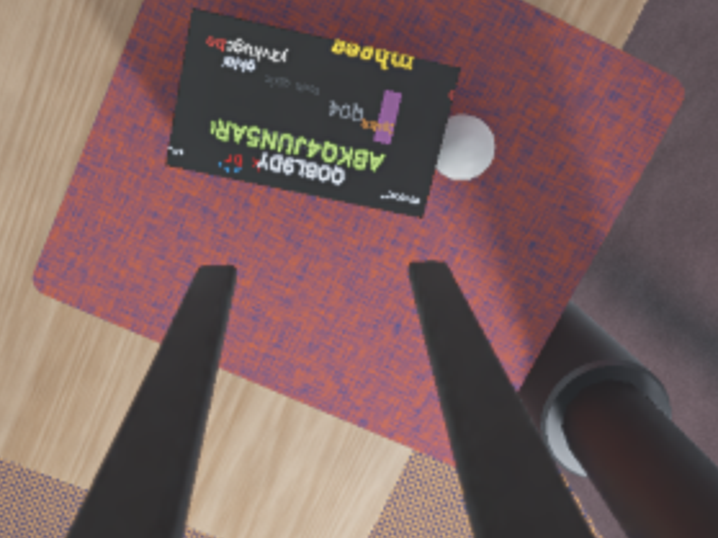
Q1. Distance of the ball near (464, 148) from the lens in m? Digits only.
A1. 0.381

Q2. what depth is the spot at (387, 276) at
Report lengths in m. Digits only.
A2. 0.444

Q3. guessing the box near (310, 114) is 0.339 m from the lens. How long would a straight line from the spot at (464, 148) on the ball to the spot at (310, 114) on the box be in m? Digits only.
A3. 0.097

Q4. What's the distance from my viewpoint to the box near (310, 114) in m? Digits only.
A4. 0.342

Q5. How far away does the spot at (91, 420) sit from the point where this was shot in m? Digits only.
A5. 0.46

